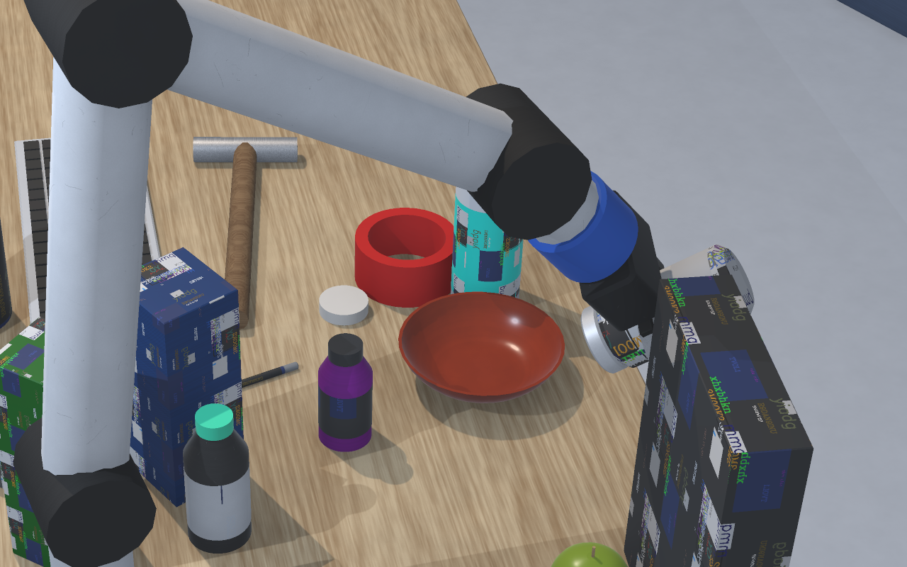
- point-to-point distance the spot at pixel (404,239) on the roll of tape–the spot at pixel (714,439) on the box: 2.1 feet.
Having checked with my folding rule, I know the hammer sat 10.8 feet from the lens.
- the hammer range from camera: 10.8 feet.
